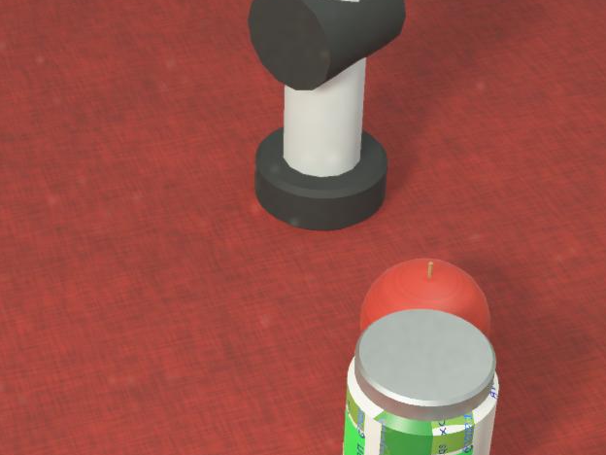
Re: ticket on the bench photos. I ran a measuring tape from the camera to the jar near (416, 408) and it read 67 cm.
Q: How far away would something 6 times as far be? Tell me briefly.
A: Going by the figure you gave, it's 402 cm.
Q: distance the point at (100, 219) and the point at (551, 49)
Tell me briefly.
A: It comes to 35 cm.
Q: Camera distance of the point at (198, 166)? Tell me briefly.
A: It's 94.7 cm away.
